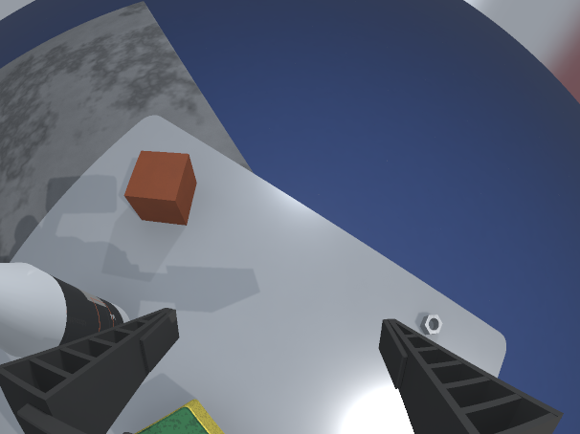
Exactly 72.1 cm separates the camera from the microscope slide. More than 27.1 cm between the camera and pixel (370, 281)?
No
